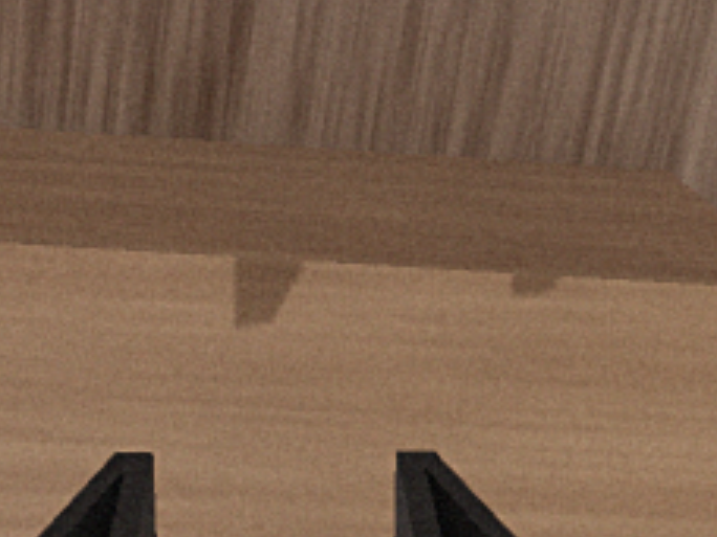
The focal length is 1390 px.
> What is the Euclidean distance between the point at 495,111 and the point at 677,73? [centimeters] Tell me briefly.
Around 2.9 centimeters, point to point.
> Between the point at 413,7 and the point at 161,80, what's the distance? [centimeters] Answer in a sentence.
I'd say 4 centimeters.
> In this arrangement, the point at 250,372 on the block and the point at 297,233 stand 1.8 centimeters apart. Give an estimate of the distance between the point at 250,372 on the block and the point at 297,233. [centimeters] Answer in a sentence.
No need to estimate: it's 1.8 centimeters.
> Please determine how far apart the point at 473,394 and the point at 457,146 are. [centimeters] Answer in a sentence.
I get 5.6 centimeters.
